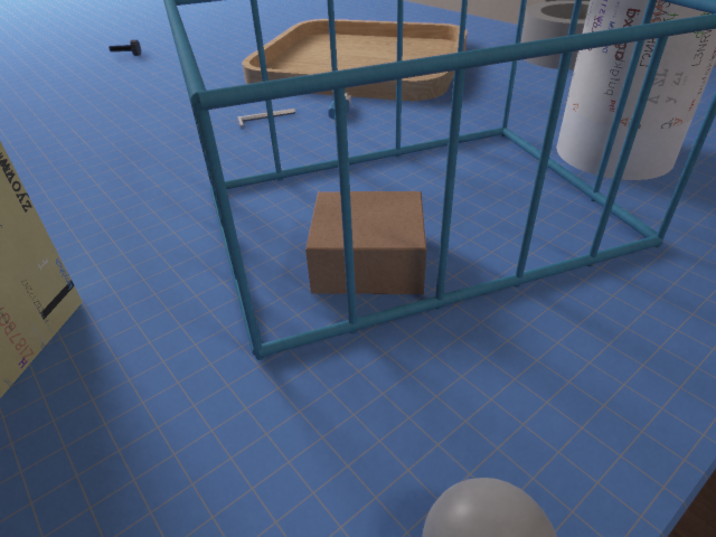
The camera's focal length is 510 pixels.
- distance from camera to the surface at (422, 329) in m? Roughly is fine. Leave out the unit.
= 0.27
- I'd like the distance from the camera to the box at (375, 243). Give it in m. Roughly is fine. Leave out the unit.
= 0.27
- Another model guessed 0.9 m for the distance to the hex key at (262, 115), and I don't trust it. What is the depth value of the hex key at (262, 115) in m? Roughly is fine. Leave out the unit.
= 0.49
